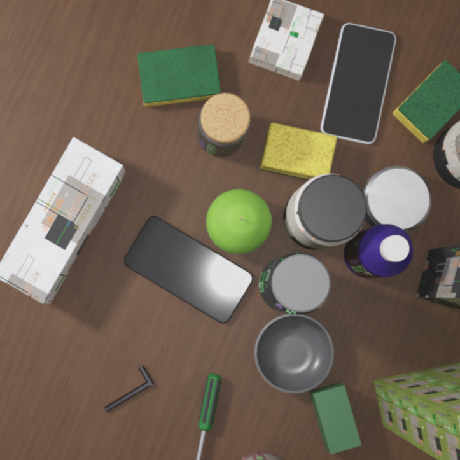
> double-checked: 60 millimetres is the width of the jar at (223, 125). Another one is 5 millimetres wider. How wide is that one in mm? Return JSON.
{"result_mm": 65}
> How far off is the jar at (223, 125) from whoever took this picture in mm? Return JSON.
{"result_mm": 1010}
